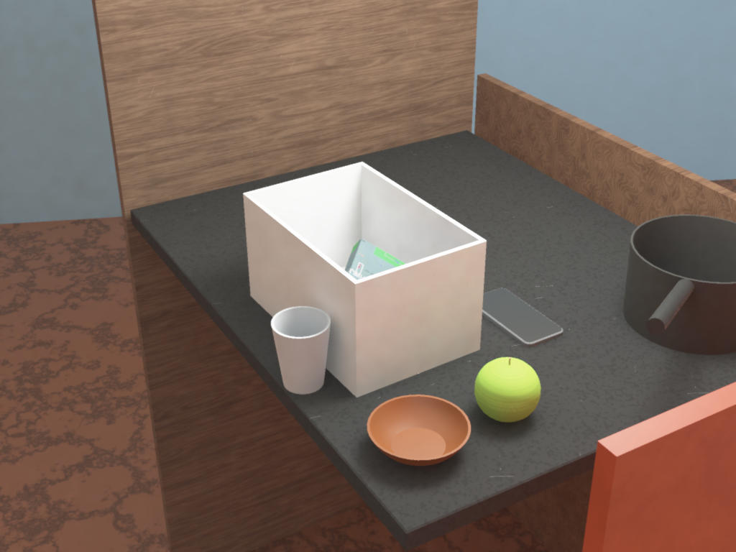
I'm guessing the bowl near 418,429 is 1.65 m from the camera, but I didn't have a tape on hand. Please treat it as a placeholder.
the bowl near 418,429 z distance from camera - 1.24 m
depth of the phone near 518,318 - 1.45 m
